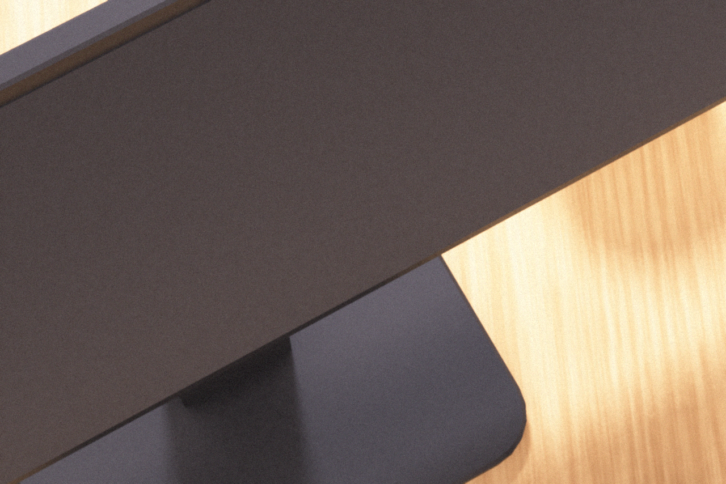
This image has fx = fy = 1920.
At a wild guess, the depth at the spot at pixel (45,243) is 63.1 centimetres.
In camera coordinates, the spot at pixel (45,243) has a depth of 54.5 centimetres.
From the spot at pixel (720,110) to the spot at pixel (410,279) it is 17.3 centimetres.
